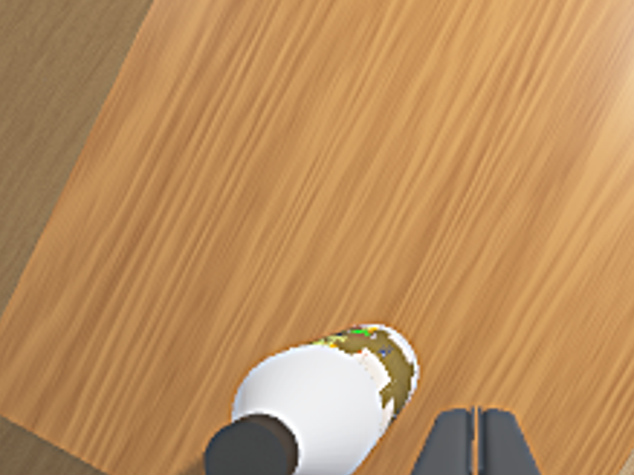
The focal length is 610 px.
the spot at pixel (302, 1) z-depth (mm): 437
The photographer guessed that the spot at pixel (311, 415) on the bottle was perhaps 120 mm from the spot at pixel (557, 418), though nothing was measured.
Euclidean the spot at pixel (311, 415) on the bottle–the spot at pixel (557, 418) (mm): 205
